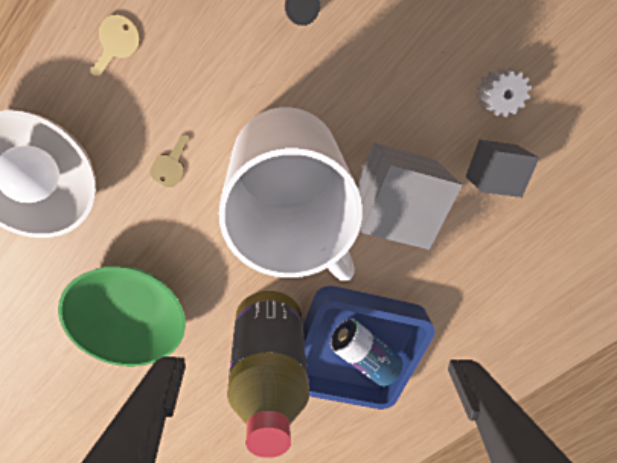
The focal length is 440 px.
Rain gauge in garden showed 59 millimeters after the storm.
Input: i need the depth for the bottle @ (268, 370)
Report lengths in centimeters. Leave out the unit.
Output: 30.6
